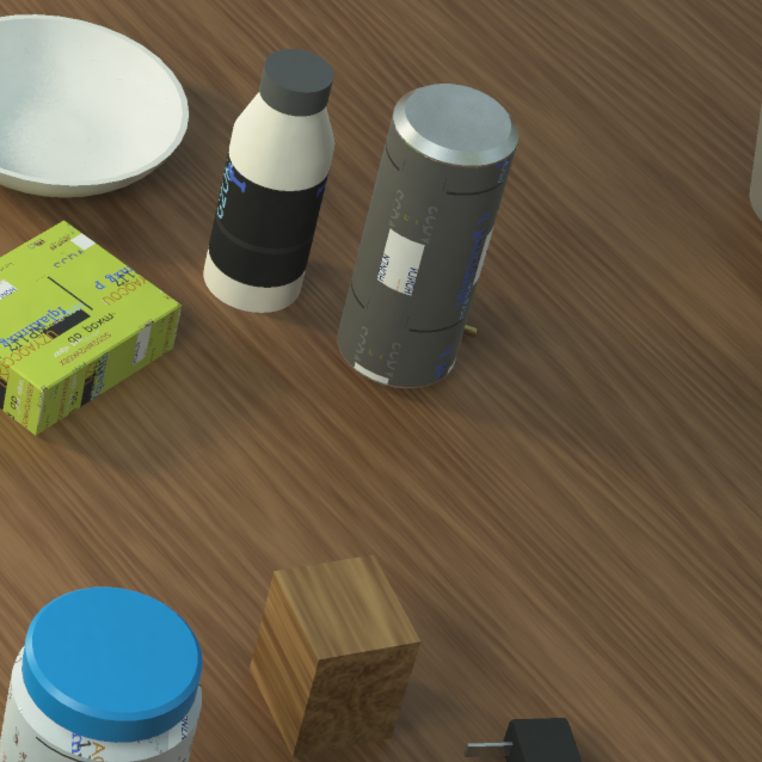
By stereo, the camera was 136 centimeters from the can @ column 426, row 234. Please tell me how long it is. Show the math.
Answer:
Depth ≈ 136.0 cm (from the question)
Opposite edges: (389, 386), (465, 87)
Span in pixels = √((465 - 389)² + (386 - 87)²) = 309 px
Focal length ≈ 3190 px
True span = depth × span in pixels / focal length = 136.0 × 309 / 3190 = 13.2 cm
